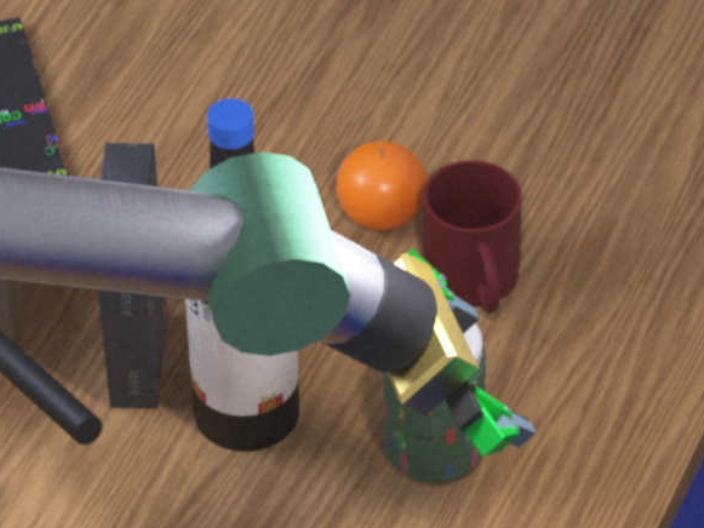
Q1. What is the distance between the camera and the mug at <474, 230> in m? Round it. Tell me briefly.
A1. It's about 2.4 m away.

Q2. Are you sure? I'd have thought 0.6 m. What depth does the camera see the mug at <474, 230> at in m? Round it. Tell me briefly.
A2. 2.4 m or so.

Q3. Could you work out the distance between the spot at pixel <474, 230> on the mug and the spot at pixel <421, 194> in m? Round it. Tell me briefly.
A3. 0.1 m

